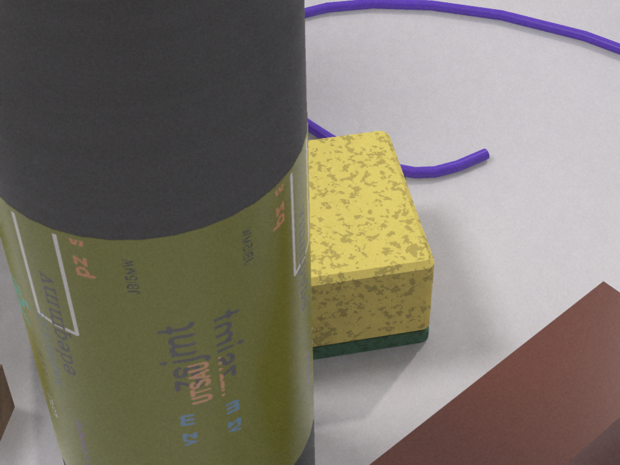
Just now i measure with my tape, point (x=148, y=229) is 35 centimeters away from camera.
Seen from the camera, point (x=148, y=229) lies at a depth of 35 centimeters.
